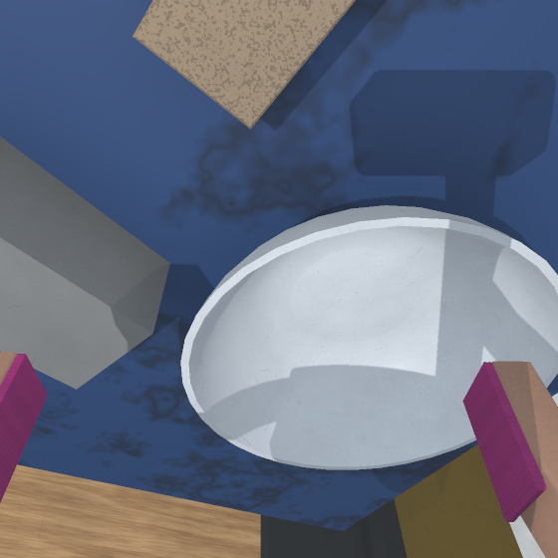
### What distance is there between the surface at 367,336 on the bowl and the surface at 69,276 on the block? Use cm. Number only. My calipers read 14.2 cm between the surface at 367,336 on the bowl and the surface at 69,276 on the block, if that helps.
14.2

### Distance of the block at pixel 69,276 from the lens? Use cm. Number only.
15.2

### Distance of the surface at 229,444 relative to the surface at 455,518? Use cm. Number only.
120.5

